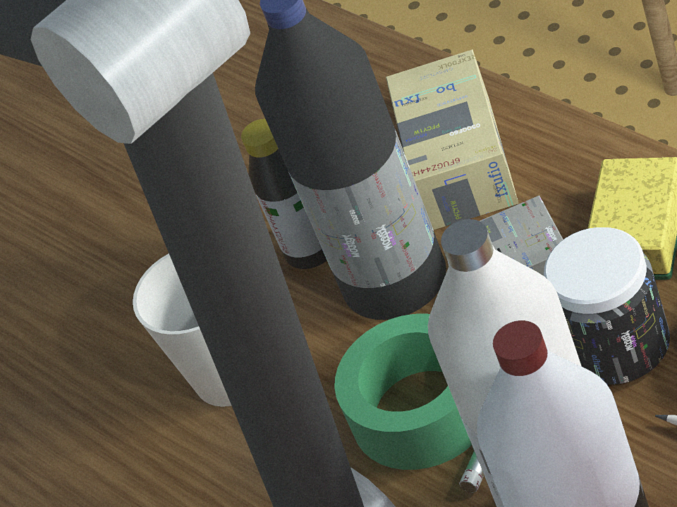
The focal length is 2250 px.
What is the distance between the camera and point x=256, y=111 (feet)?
6.6 ft
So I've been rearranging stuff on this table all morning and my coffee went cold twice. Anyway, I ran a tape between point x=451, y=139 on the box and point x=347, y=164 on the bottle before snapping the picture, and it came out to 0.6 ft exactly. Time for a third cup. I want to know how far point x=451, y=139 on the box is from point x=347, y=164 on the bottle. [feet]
0.6 ft
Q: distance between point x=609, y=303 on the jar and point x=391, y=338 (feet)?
0.6 ft
